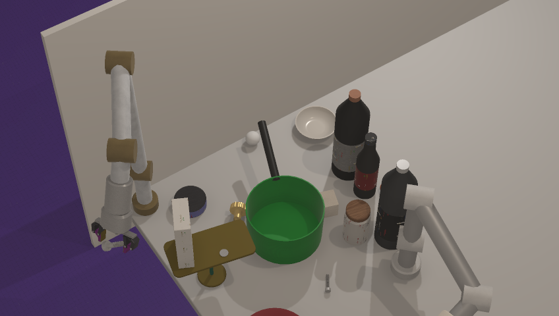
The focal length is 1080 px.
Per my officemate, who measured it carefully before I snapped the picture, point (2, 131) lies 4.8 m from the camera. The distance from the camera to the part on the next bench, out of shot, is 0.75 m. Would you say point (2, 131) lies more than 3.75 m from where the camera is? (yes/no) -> yes
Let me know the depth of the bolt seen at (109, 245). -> 3.04 m
